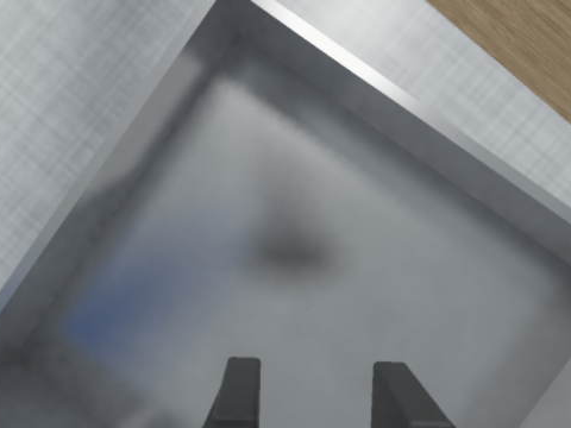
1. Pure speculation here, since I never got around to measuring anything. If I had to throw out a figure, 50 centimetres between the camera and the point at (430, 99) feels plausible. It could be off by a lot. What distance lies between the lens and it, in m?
0.216 metres
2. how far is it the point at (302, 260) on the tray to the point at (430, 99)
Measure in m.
0.103 metres
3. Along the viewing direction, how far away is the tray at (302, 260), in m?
0.214 metres
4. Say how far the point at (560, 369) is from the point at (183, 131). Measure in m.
0.221 metres
